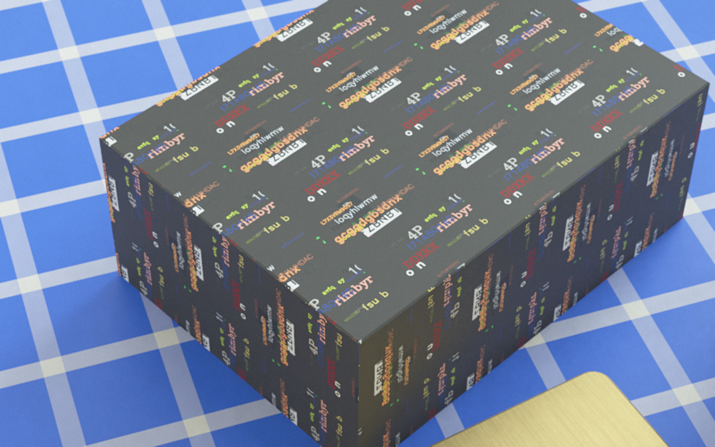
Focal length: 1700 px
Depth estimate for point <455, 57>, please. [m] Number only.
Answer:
0.802
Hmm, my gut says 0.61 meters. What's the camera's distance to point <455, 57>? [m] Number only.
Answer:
0.802
